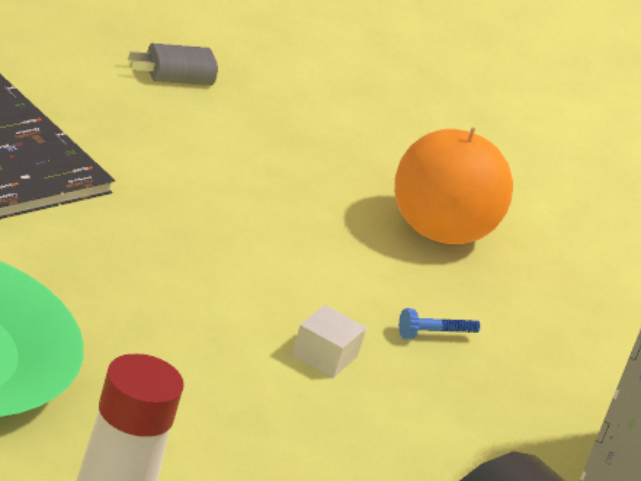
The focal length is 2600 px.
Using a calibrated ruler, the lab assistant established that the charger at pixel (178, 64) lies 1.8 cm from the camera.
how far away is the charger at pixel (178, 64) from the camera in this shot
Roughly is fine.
That 1.8 cm doesn't fit this picture. I'd estimate 1.8 metres.
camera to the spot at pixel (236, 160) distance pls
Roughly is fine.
~1.7 metres
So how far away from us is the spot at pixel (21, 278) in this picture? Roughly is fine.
~1.5 metres
